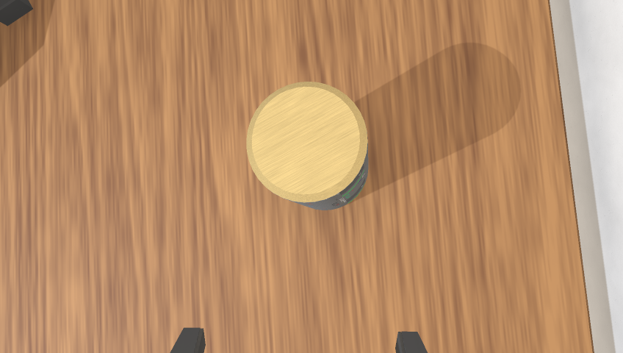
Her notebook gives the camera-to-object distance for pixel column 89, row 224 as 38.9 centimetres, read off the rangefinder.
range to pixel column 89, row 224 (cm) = 38.9
